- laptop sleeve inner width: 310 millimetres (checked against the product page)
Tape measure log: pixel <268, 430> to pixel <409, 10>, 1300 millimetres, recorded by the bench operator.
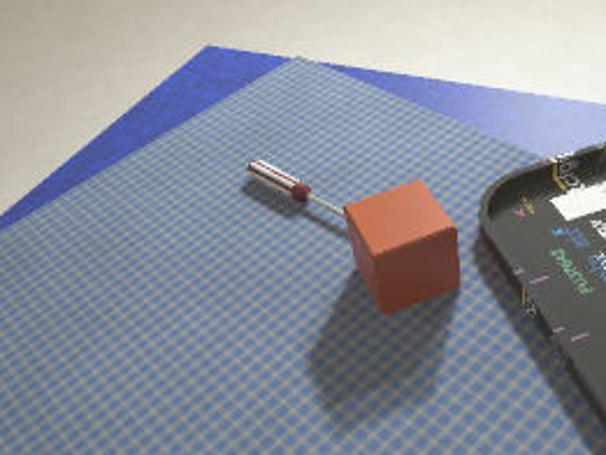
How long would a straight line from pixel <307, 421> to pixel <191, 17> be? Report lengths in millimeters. ~1467 millimetres
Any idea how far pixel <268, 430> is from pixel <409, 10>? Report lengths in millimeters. 1300 millimetres
